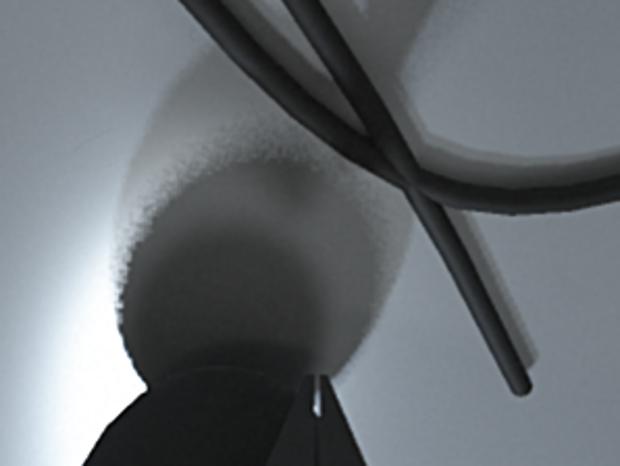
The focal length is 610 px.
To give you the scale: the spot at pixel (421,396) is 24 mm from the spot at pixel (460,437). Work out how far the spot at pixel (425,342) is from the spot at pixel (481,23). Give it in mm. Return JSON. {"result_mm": 94}
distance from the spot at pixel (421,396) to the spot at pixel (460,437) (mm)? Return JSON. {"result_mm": 24}
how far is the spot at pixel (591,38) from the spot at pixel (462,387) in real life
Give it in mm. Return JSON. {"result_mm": 110}
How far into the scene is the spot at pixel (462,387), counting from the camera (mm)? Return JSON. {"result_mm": 195}
